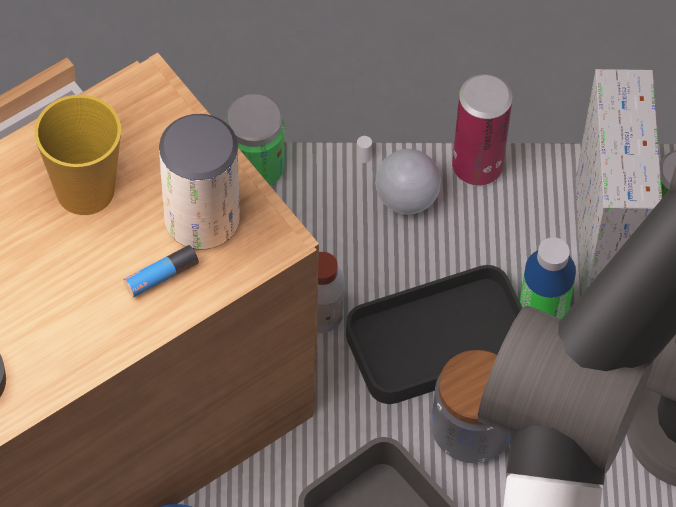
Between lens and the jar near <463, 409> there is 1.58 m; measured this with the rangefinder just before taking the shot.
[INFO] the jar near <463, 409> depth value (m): 1.58
